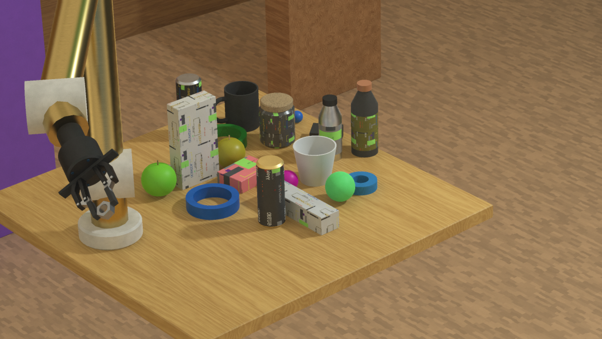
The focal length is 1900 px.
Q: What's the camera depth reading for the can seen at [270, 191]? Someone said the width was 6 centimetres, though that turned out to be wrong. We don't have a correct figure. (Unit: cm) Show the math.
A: Actual size: about 5.1 cm
Endpoints: (257, 192), (284, 191)
Apparent size = sqrt((284 - 257)^2 + (192 - 191)^2) = 27 px
Depth = focal length * actual size / apparent size = 1900 * 5.1 / 27 = 358.9 cm
